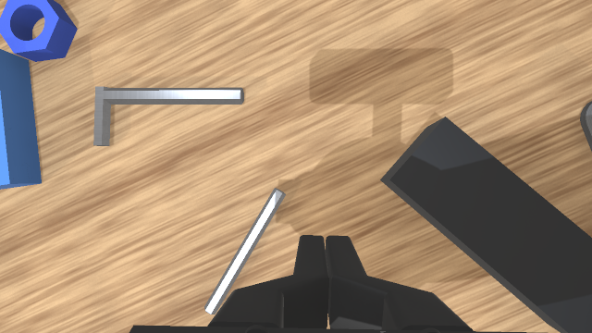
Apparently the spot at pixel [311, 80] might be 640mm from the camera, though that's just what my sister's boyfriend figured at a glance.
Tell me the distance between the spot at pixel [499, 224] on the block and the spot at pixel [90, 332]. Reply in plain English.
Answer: The straight-line distance between the spot at pixel [499, 224] on the block and the spot at pixel [90, 332] is 226mm.
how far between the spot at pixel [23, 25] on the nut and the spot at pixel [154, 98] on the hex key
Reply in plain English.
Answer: In the real scene, the spot at pixel [23, 25] on the nut and the spot at pixel [154, 98] on the hex key are separated by 91mm, point to point.
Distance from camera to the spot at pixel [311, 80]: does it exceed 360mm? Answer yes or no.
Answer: No.
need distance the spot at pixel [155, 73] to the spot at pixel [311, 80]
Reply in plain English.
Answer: As the crow flies, the spot at pixel [155, 73] to the spot at pixel [311, 80] is 90mm.
